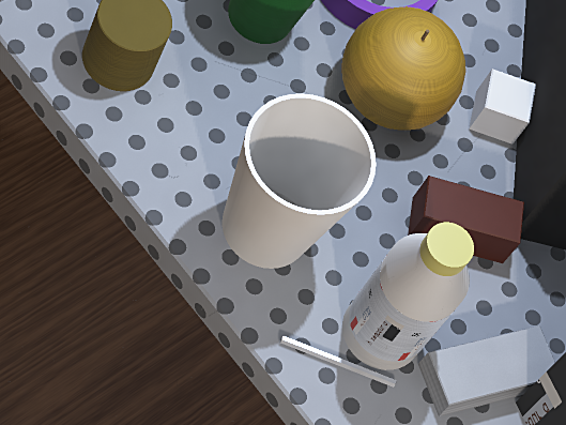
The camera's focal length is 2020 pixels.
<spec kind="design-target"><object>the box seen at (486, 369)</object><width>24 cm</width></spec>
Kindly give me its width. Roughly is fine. 4 cm
